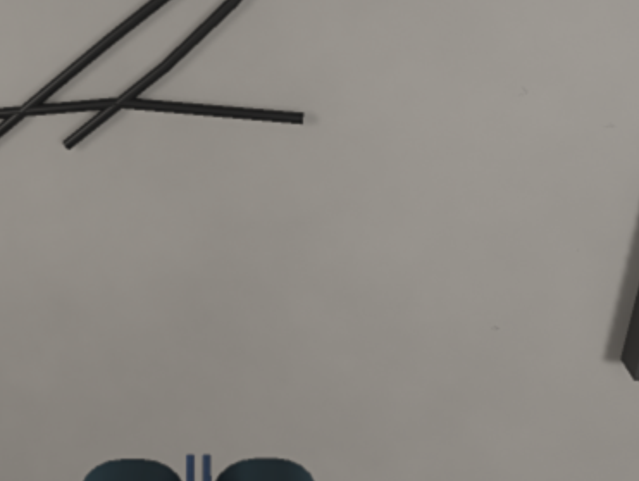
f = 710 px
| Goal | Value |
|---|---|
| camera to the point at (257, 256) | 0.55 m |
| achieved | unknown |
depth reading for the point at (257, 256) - 0.29 m
